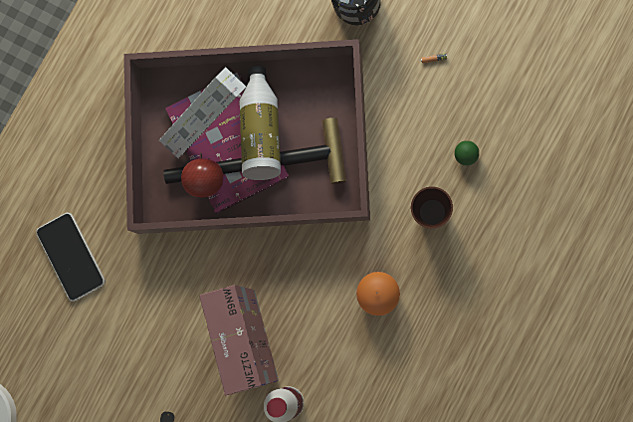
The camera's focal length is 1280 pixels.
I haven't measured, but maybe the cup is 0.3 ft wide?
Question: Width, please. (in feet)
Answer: ~0.2 ft

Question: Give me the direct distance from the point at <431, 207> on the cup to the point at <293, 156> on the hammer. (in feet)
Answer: ~0.8 ft

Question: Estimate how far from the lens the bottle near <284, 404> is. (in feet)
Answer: ~6.5 ft

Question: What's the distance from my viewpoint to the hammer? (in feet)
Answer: ~7.2 ft

